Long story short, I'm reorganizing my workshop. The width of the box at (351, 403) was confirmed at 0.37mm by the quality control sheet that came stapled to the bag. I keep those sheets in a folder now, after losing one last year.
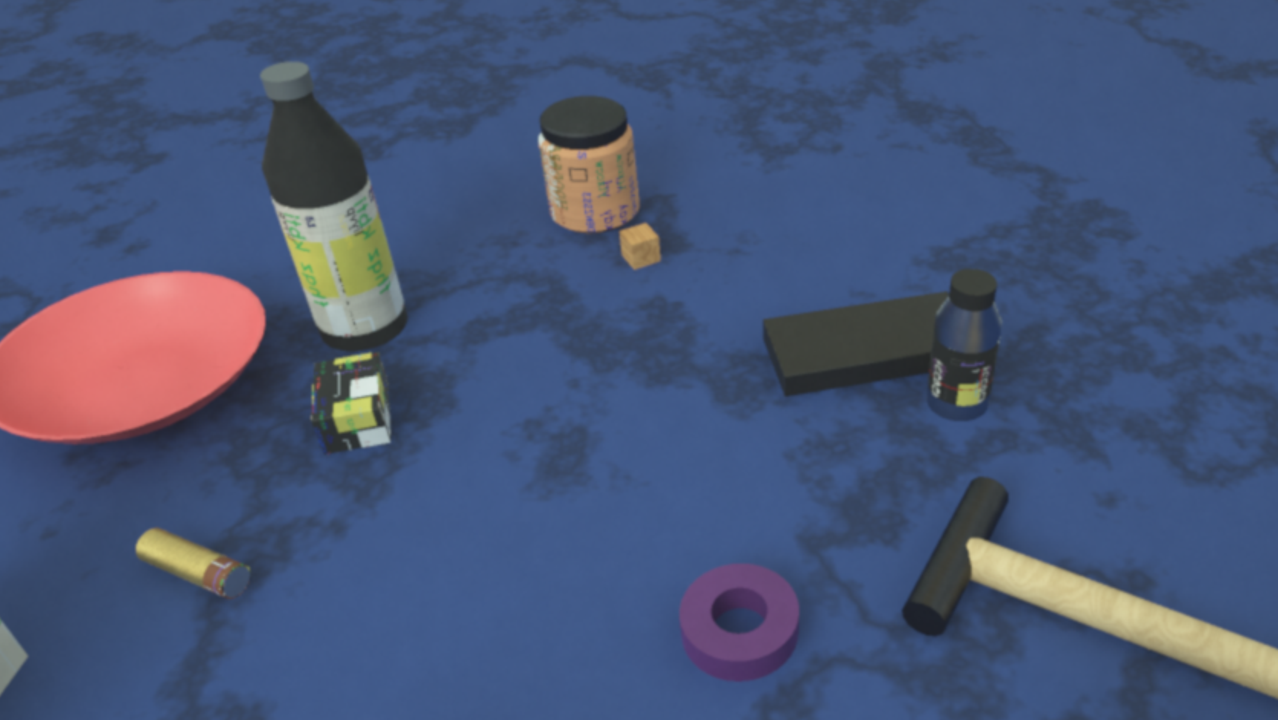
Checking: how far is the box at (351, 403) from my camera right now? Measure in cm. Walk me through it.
0.37mm can't be right, so I'll go by the picture.
Actual size ≈ 4.9 cm
Edges: (312, 410), (387, 396)
Size in pixels = √((387 − 312)² + (410 − 396)²) = 76 px
Focal length ≈ 1090 px
Depth = focal length × actual size / size in pixels = 1090 × 4.9 / 76 = 70.3 cm
